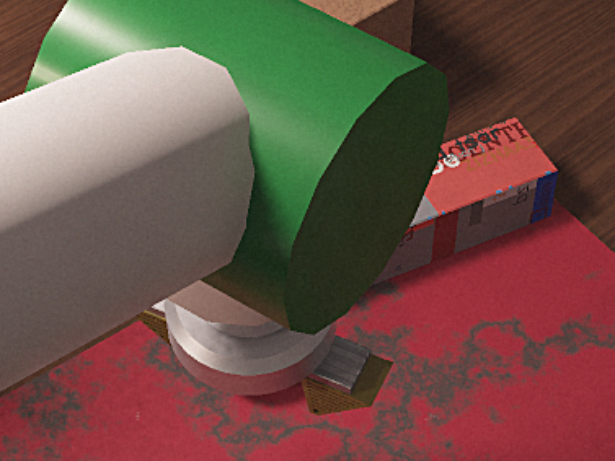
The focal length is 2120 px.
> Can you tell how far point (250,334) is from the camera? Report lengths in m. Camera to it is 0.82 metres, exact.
0.82
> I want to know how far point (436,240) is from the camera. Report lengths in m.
1.047
